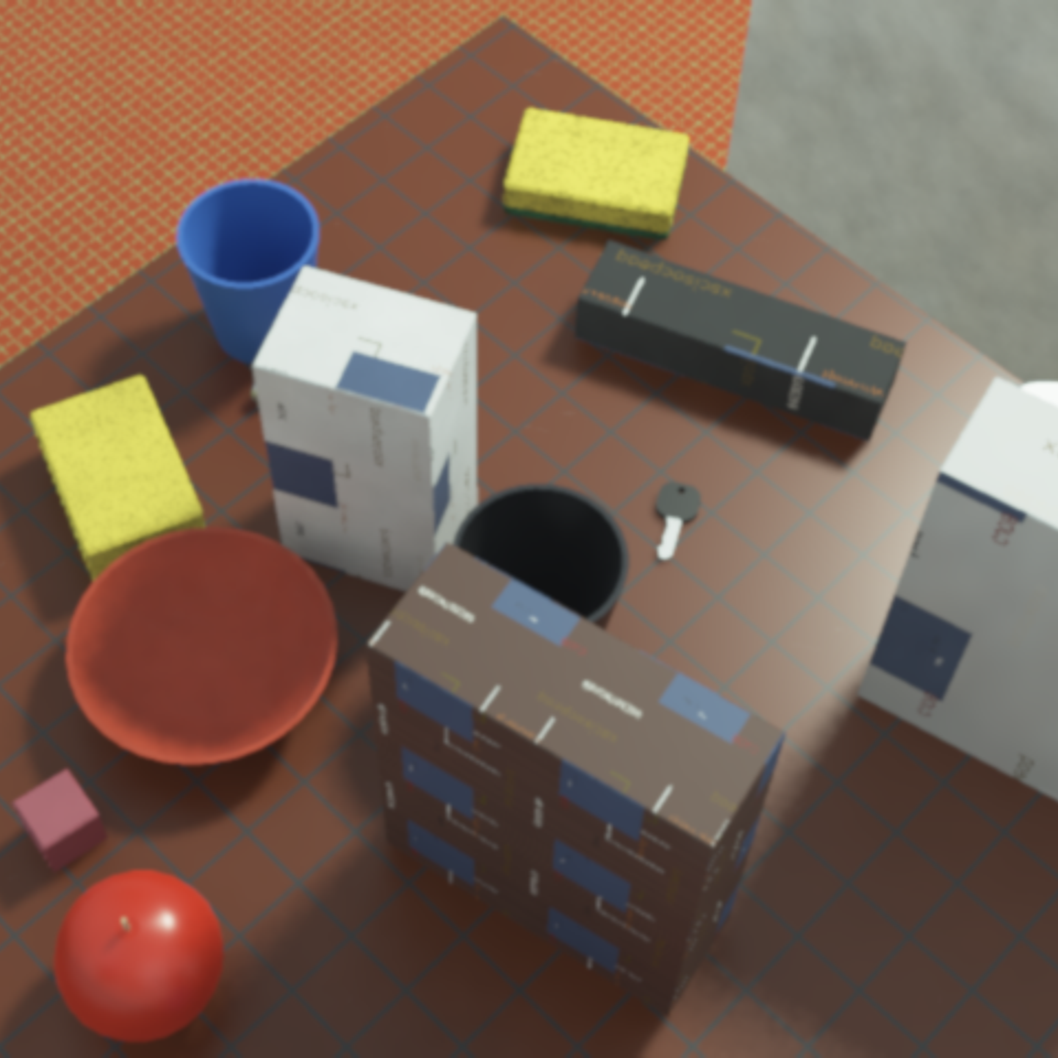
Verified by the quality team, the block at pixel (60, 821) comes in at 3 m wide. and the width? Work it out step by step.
3 m can't be right, so I'll go by the picture.
Depth: about 89.8 cm
Endpoints: (31, 838), (87, 803)
Size in pixels = sqrt((87 - 31)^2 + (838 - 803)^2) = 66 px
Focal length: about 1900 px
Actual size = depth * size in pixels / focal length = 89.8 * 66 / 1900 = 3.1 cm
